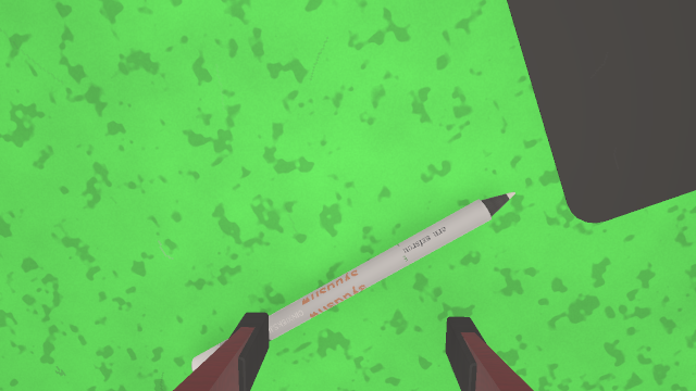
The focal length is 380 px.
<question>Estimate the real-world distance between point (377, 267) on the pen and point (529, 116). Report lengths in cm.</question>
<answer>Around 7.8 cm, point to point.</answer>
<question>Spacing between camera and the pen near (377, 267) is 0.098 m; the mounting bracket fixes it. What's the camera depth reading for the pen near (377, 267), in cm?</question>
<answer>That's 9.8 cm.</answer>
